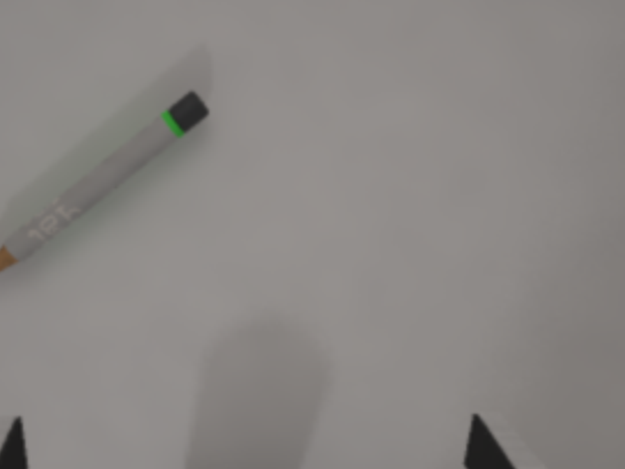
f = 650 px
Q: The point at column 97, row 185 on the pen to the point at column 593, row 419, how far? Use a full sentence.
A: Measured in 3D, the distance from the point at column 97, row 185 on the pen to the point at column 593, row 419 is 10in.
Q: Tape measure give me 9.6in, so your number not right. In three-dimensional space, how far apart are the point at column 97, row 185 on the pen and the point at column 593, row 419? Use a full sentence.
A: The segment joining the point at column 97, row 185 on the pen and the point at column 593, row 419 has a length of 9.6in.
